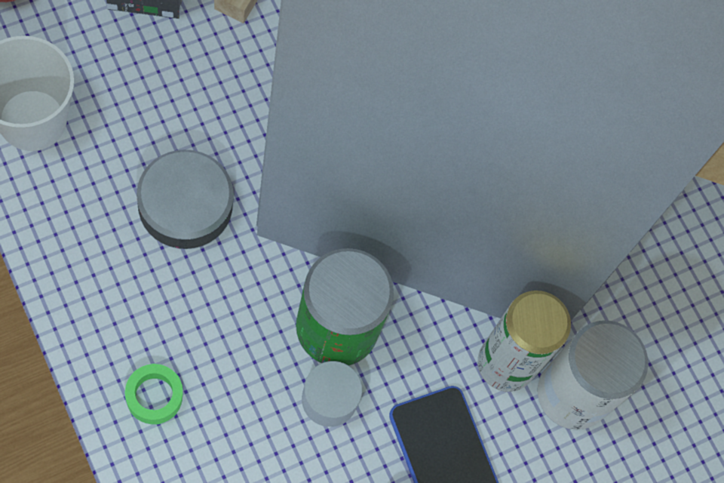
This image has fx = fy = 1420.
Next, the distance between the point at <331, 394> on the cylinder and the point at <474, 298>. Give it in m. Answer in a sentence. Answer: That's roughly 0.157 metres.
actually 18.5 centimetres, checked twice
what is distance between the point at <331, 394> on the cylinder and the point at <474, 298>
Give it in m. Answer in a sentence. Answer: It's 0.185 metres.
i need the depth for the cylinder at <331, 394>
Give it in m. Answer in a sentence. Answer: That's 1.418 metres.
